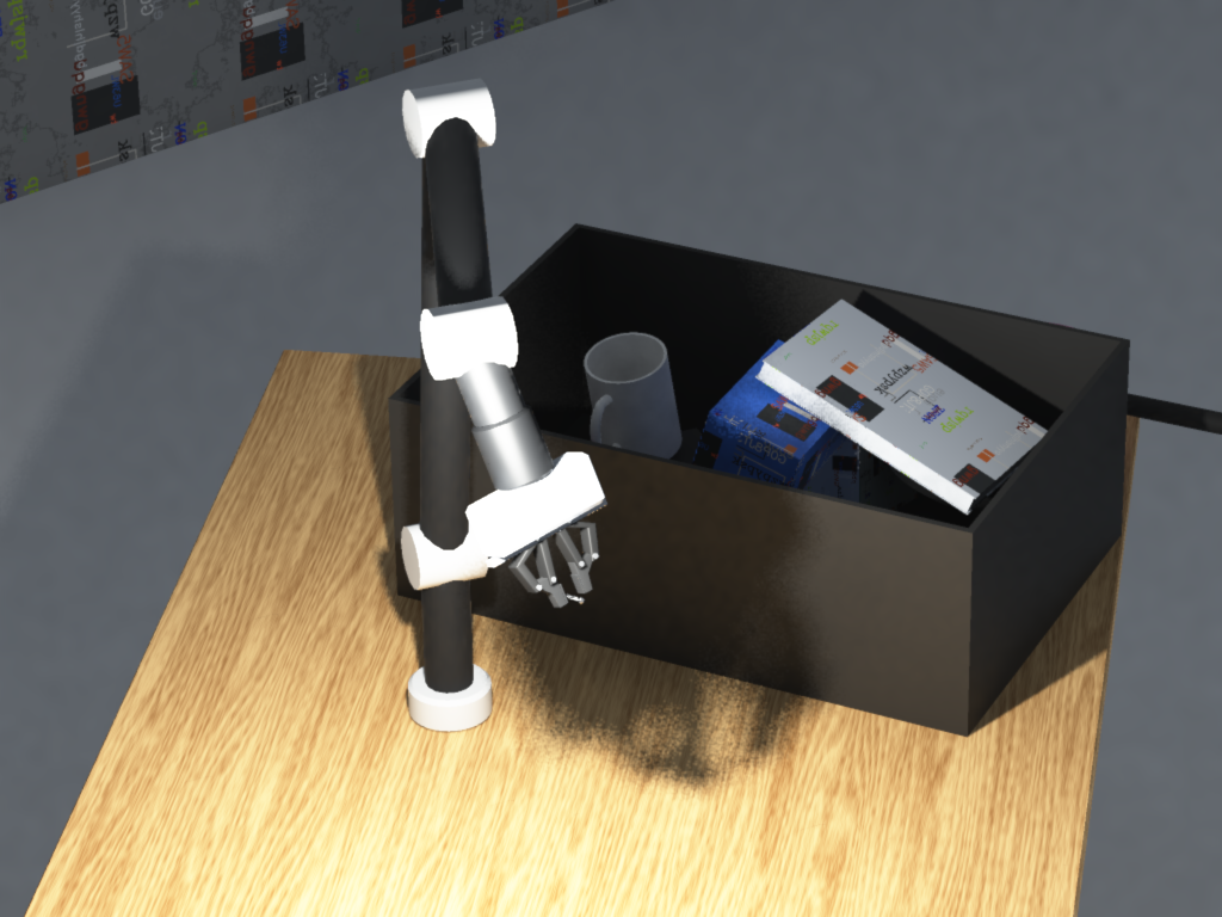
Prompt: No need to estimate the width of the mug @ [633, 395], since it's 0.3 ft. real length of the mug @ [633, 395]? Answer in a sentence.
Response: It's 0.4 ft long.

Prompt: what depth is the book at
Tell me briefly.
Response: 16.6 ft from the camera.

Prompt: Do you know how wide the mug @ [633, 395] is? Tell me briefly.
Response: 0.3 ft

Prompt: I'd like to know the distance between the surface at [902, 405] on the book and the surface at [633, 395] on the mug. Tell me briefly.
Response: 1 ft

